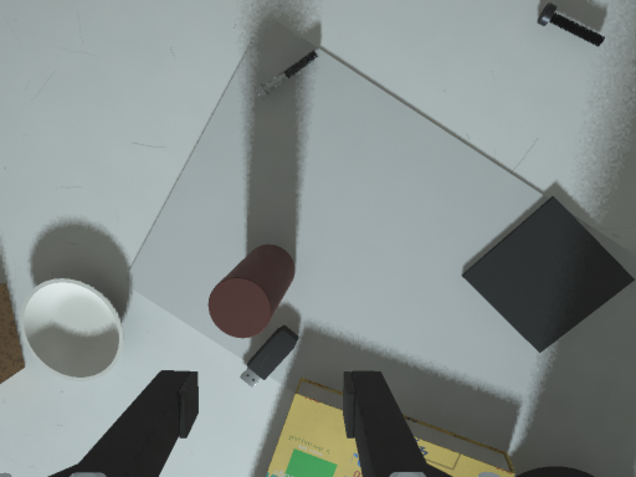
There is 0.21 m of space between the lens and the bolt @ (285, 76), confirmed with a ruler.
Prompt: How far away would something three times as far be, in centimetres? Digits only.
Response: 63

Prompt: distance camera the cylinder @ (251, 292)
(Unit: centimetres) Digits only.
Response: 18.4

